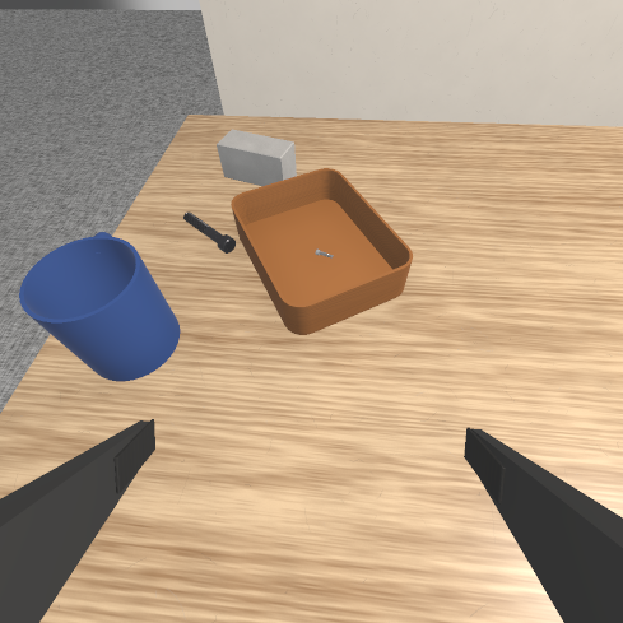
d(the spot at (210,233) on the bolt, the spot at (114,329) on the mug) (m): 0.18
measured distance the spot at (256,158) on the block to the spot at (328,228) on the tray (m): 0.13
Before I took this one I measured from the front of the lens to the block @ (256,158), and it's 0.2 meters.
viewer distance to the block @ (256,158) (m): 0.2
